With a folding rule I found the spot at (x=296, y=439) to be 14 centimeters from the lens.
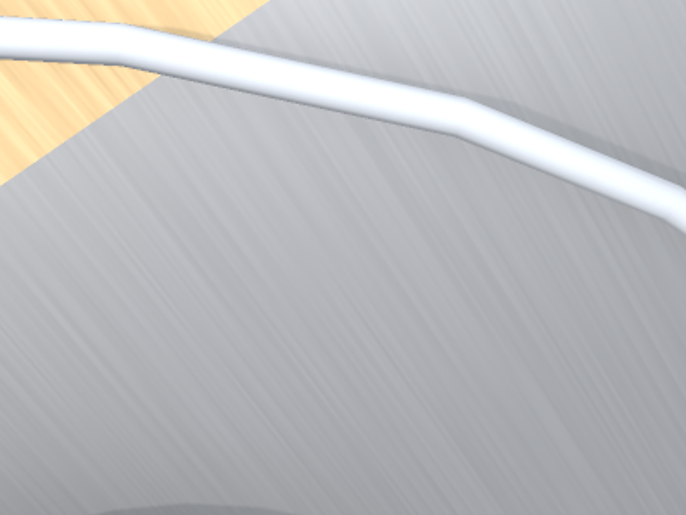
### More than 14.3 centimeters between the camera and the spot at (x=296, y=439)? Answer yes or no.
No

